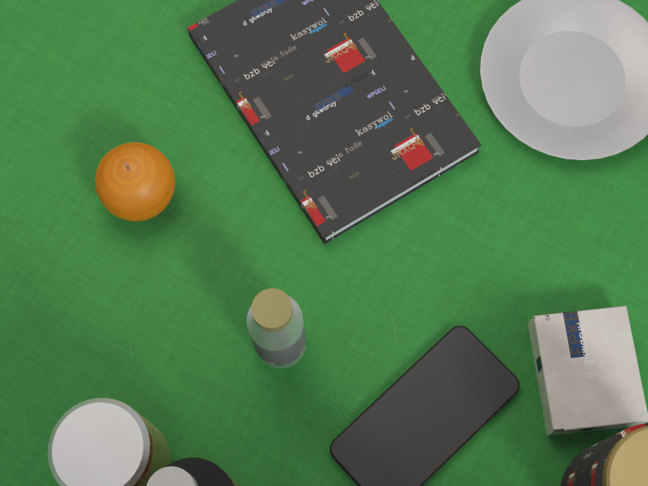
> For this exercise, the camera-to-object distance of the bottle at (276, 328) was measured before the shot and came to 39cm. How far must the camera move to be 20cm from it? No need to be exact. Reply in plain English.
It works out to 19cm.
